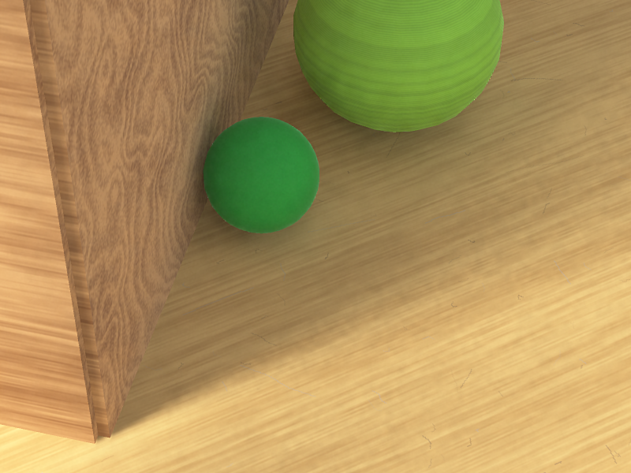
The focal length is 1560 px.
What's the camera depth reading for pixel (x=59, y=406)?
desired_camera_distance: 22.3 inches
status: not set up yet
20 inches
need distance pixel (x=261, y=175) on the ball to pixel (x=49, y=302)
4.4 inches
